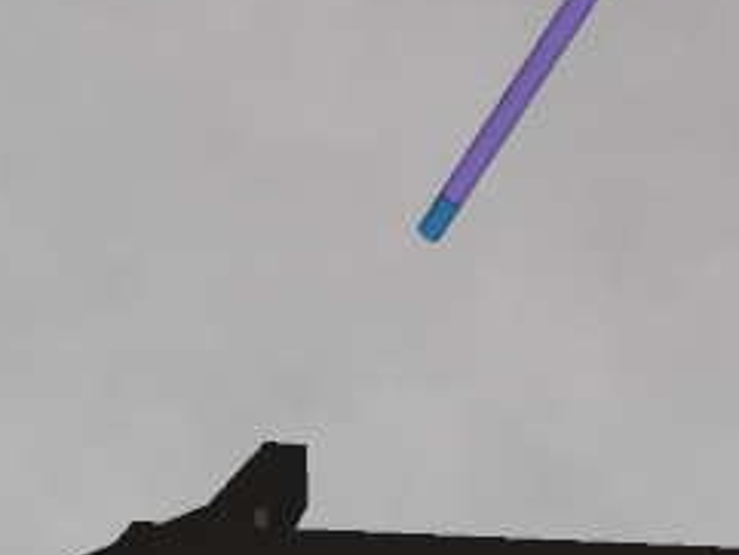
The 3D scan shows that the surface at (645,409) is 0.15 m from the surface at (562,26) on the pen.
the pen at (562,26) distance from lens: 0.33 m.
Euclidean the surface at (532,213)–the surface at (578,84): 0.05 m.
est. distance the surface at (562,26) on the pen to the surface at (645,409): 0.15 m.
